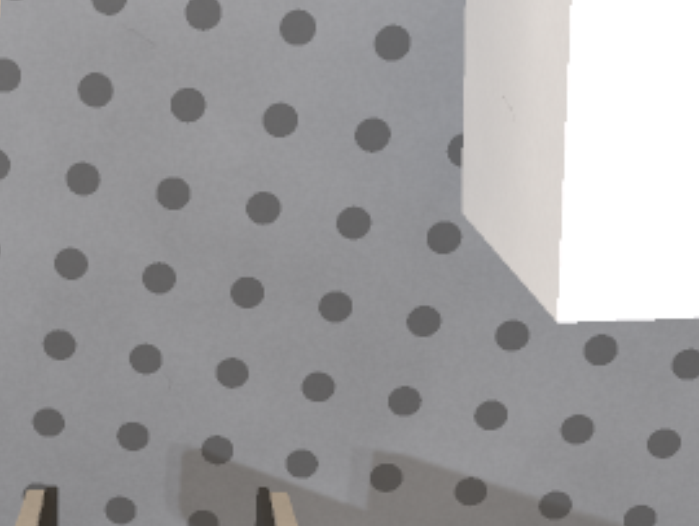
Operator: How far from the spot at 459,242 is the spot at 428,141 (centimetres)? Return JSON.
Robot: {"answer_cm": 1.7}
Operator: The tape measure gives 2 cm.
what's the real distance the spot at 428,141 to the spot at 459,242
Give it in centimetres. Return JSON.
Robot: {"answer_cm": 2}
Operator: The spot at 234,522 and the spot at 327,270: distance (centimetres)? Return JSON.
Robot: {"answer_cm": 5.6}
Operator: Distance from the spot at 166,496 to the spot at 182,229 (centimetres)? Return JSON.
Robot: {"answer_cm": 5.5}
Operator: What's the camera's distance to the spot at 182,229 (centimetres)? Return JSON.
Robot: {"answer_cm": 16.9}
